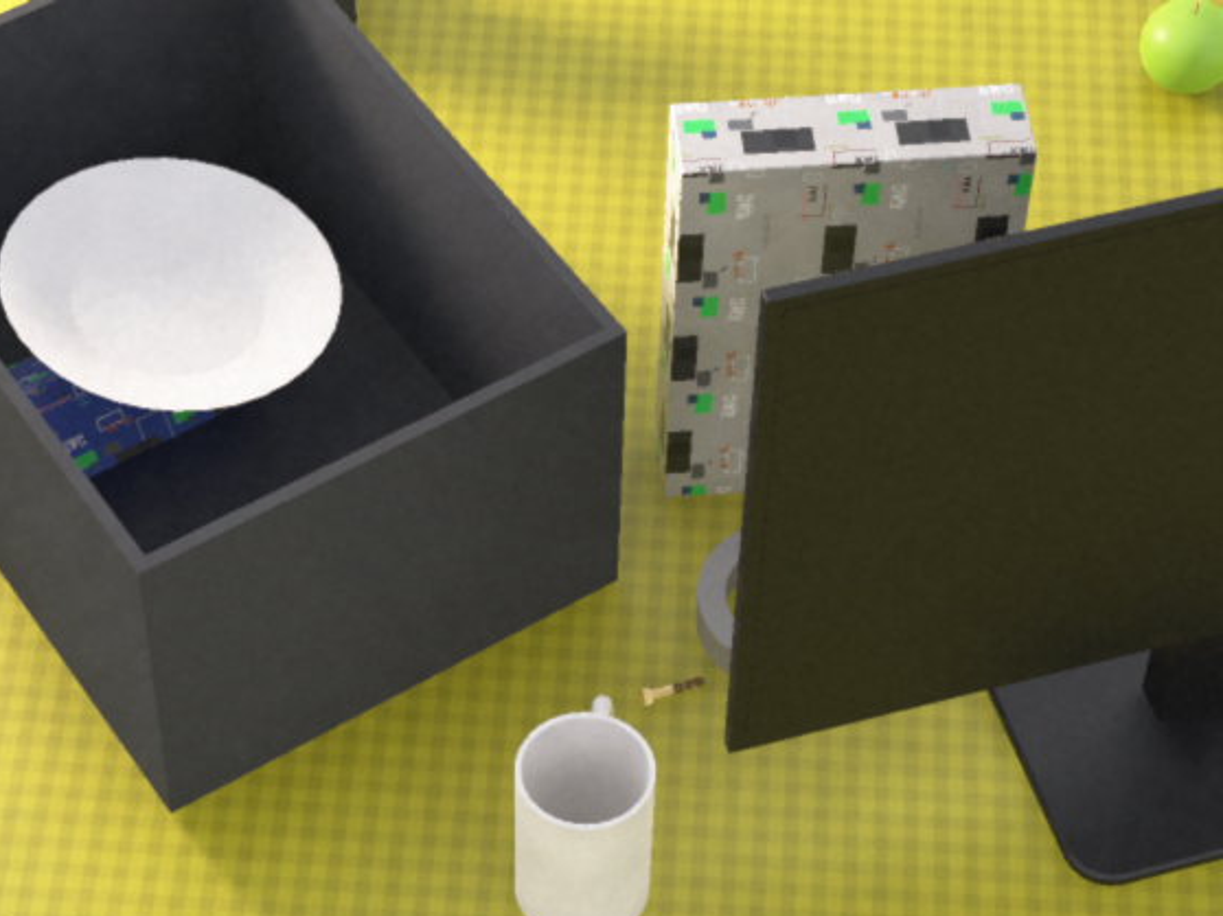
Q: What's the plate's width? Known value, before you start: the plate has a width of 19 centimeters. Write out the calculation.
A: True span ≈ 19.0 cm (your figure)
No estimate is needed, so the answer is 19.0 cm.
